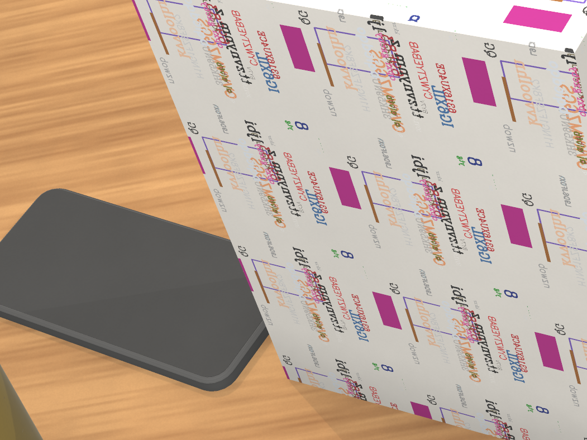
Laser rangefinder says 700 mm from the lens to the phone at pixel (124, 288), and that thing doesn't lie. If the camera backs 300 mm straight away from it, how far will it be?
1000 mm
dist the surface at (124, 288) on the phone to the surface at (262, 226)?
About 115 mm
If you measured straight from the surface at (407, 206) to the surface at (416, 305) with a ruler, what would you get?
About 46 mm
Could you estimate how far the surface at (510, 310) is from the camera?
About 566 mm
